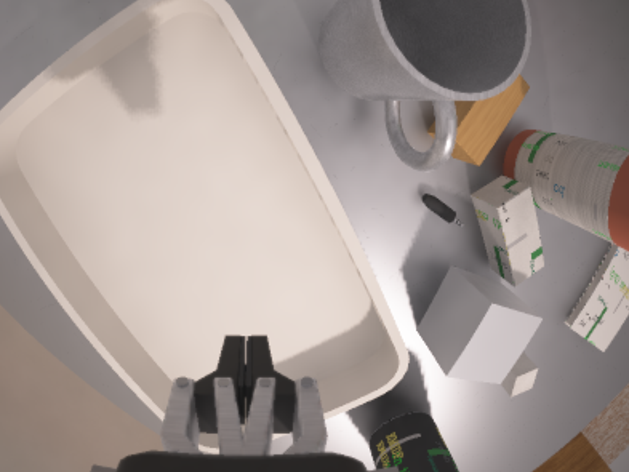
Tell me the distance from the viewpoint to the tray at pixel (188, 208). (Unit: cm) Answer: 23.7 centimeters
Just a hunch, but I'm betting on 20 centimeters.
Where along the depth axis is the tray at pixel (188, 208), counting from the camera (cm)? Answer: 23.7 centimeters
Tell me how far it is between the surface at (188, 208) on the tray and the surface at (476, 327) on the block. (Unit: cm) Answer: 21.5 centimeters
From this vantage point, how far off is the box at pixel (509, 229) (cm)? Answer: 24.3 centimeters
